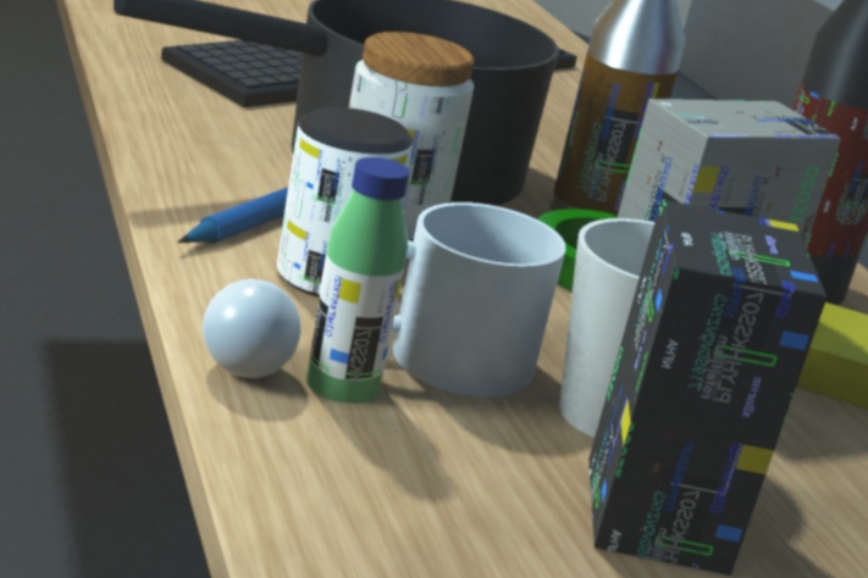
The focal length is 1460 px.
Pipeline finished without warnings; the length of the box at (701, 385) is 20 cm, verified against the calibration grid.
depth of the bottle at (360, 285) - 90 cm.
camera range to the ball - 91 cm.
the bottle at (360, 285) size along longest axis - 16 cm.
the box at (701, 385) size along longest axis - 20 cm.
